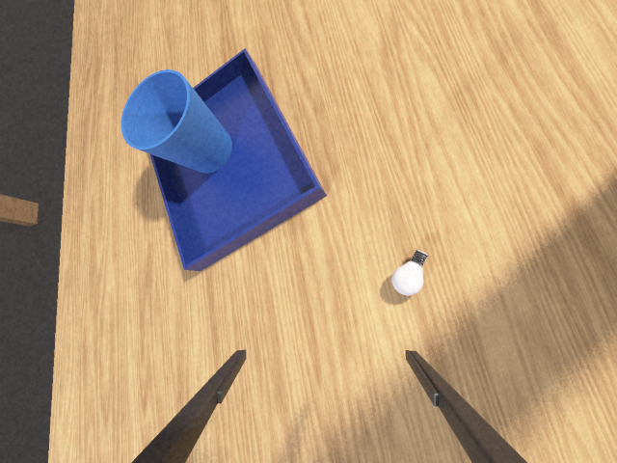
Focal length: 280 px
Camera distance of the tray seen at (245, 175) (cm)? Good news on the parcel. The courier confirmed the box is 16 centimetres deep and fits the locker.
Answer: 33
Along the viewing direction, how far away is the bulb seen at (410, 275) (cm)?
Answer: 22.8
